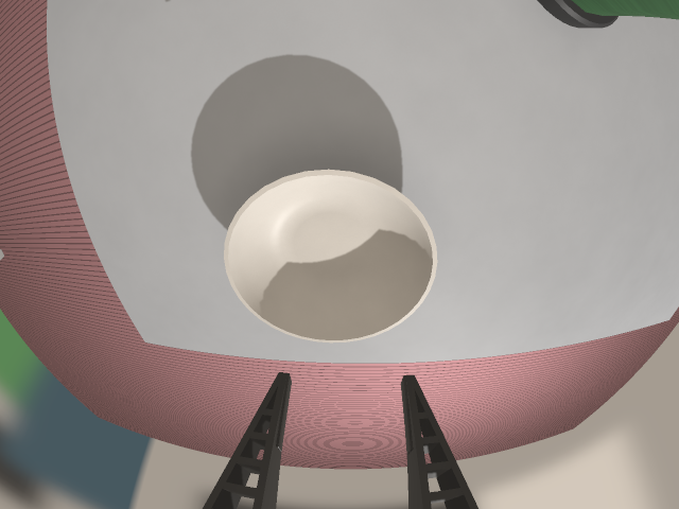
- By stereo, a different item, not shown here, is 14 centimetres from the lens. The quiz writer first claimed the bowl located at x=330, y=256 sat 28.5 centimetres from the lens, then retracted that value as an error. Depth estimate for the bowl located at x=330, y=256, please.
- The camera is separated from the bowl located at x=330, y=256 by 21.2 centimetres.
